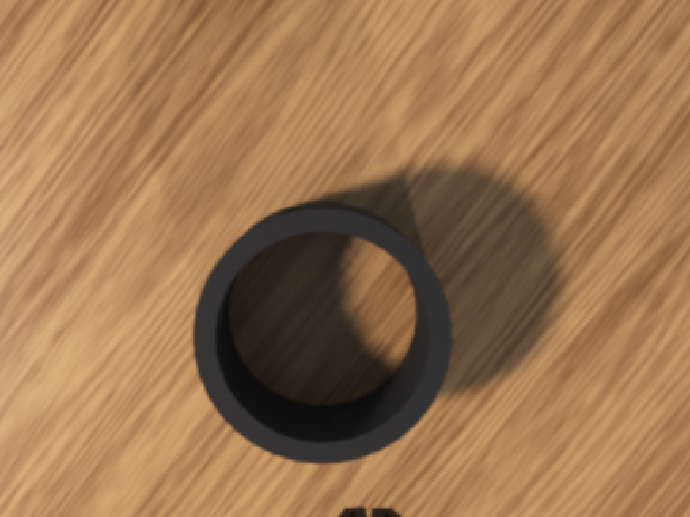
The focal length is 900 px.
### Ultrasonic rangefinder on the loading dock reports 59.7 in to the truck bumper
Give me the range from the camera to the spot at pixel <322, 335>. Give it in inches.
14.4 in

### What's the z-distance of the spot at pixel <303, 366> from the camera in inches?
14.4 in

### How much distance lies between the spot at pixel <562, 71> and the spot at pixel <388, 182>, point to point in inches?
3.2 in

